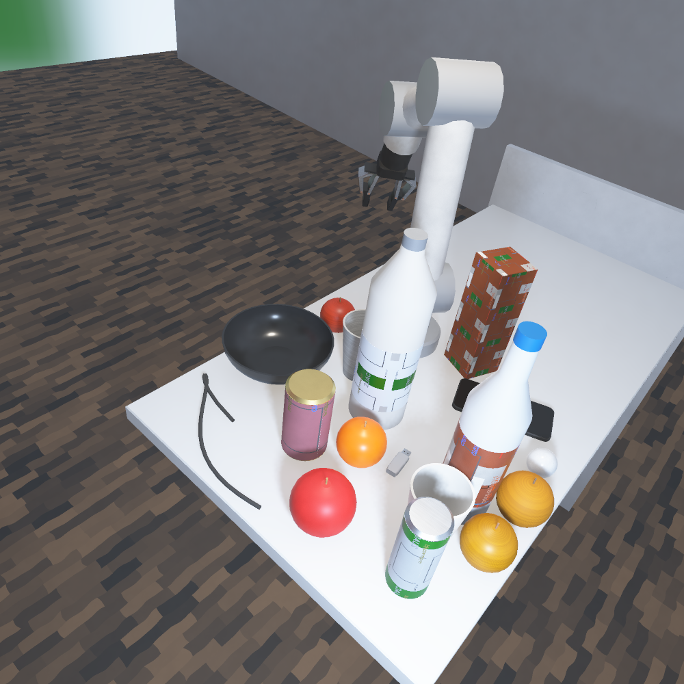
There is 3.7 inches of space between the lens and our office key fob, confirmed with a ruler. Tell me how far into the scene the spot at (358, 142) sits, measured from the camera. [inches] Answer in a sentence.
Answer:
Its depth is about 150.5 inches.
